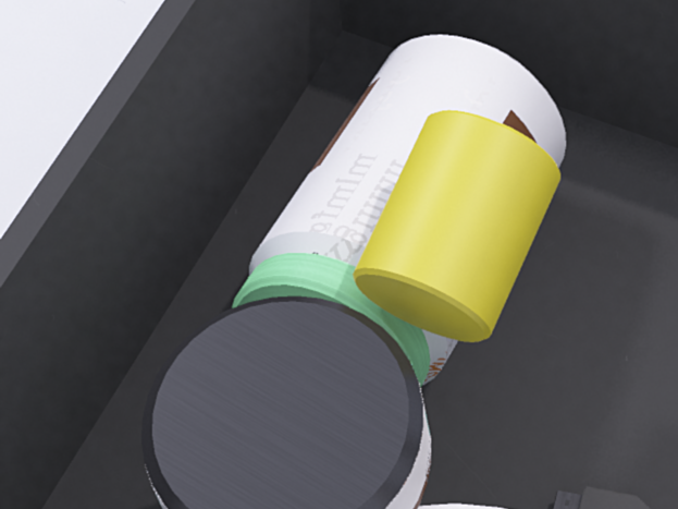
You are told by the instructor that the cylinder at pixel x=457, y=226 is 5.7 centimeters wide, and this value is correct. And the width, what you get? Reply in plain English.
The width of the cylinder at pixel x=457, y=226 is 5.7 centimeters.
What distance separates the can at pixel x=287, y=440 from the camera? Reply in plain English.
Relative to the camera, the can at pixel x=287, y=440 sits at a depth of 91.5 centimeters.
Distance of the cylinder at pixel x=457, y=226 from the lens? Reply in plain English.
In camera coordinates, the cylinder at pixel x=457, y=226 has a depth of 94.2 centimeters.
